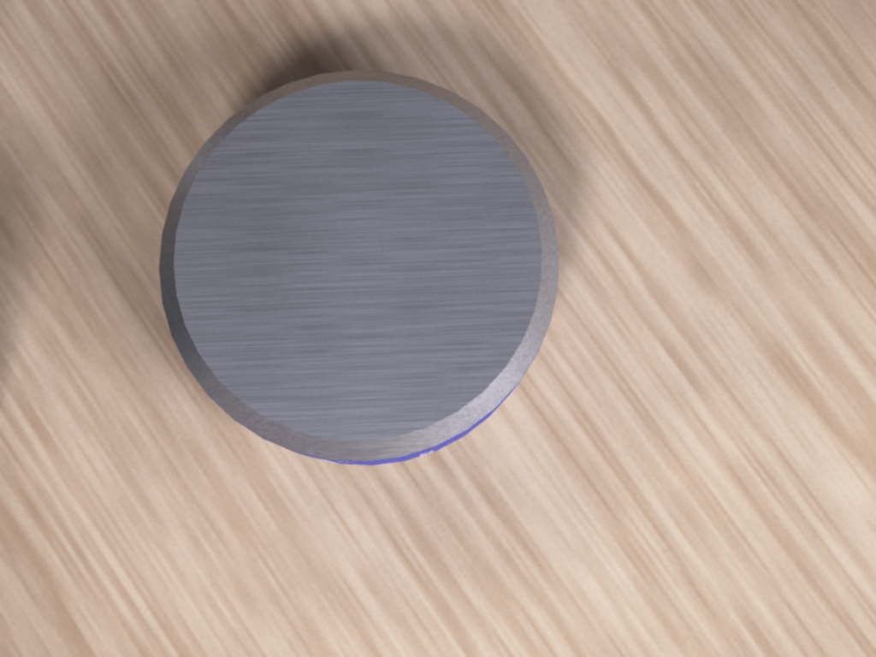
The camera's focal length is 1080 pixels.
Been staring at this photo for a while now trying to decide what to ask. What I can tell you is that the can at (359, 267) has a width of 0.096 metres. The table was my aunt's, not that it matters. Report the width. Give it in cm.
9.6 centimeters.

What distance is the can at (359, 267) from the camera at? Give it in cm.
25.8 centimeters.

